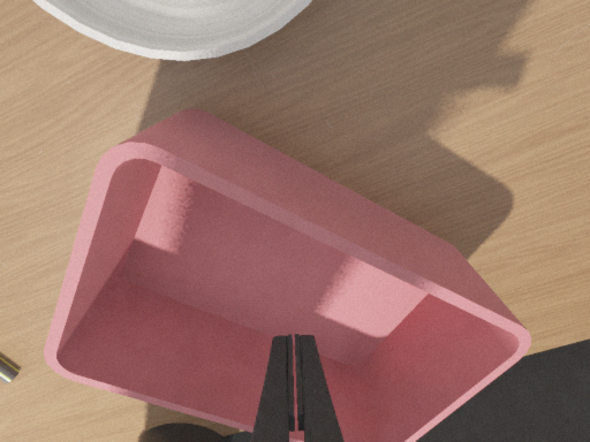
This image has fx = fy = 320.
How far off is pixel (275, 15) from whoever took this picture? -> ~4.7 inches.
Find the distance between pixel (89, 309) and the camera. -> ~6.7 inches.
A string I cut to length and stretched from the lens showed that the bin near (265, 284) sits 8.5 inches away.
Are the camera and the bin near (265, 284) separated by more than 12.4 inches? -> No.
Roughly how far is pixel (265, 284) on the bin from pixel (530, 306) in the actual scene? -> ~7.7 inches.
